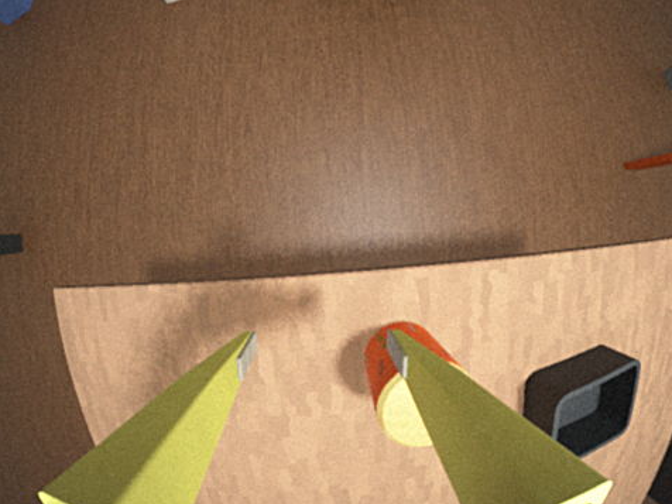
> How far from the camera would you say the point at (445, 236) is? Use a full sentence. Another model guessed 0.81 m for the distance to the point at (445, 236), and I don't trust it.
Measured from the camera, the point at (445, 236) is 1.223 m away.
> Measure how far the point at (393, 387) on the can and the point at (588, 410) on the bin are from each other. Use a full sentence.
From the point at (393, 387) on the can to the point at (588, 410) on the bin it is 0.355 m.
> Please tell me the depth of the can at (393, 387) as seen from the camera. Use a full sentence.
The range from the camera to the can at (393, 387) is 0.206 m.
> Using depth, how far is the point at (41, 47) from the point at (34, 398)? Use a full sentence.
Measured in 3D, the distance from the point at (41, 47) to the point at (34, 398) is 2.167 m.
